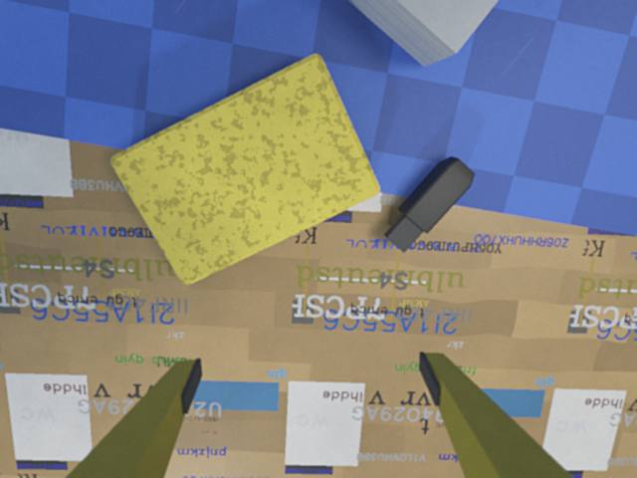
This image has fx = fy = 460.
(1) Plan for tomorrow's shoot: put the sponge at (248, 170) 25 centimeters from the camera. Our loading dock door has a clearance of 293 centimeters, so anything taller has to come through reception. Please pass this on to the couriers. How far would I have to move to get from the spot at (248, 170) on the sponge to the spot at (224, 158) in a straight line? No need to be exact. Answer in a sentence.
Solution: Measured point to point, the spot at (248, 170) on the sponge and the spot at (224, 158) are 1 centimeter apart.
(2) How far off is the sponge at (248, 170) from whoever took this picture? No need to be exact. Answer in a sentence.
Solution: Measured from the camera, the sponge at (248, 170) is 21 centimeters away.
